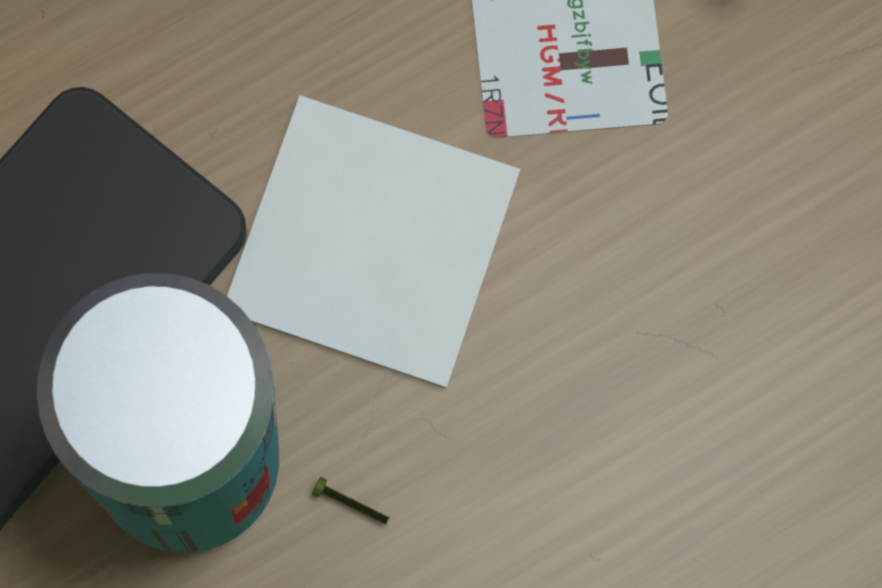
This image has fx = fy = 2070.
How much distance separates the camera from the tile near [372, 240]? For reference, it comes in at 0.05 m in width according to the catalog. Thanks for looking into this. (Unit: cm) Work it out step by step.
True size ≈ 5.0 cm, as given
Edges: (261, 203), (482, 278)
Size in pixels = √((482 - 261)² + (278 - 203)²) = 233 px
Depth = focal length · true size / size in pixels = 2070 · 5.0 / 233 = 44.4 cm
